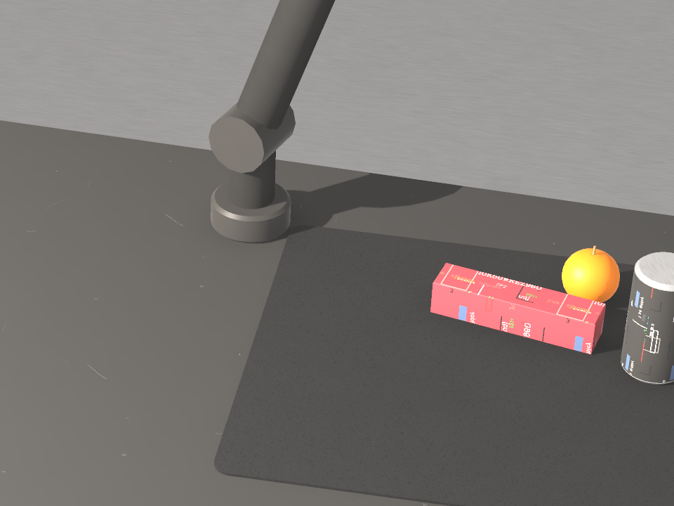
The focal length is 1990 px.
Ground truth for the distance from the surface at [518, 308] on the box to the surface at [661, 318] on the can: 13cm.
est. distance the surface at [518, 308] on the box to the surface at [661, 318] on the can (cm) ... 13
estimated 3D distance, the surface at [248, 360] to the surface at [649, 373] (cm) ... 33
